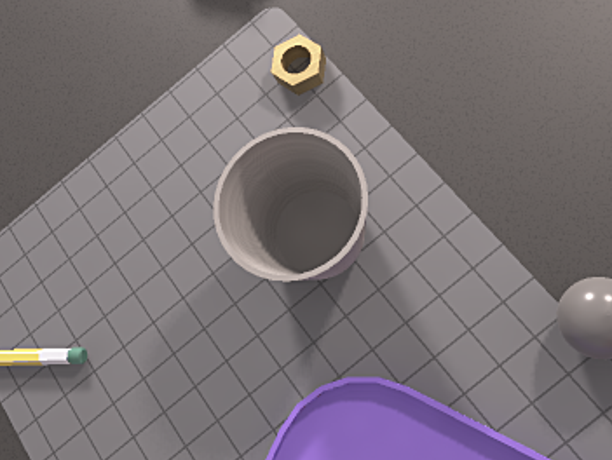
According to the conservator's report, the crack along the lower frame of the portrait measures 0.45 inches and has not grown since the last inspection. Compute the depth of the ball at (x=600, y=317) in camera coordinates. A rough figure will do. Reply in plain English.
The distance between the lens and the ball at (x=600, y=317) is 14 inches.
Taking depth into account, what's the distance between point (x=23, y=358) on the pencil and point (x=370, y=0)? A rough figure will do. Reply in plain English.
In the real scene, point (x=23, y=358) on the pencil and point (x=370, y=0) are separated by 13 inches, point to point.
